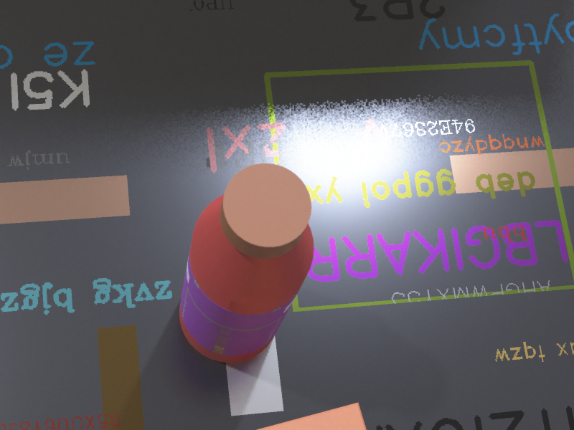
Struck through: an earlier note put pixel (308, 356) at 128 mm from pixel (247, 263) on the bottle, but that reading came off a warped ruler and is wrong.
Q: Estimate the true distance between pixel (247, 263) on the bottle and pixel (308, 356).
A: 131 mm
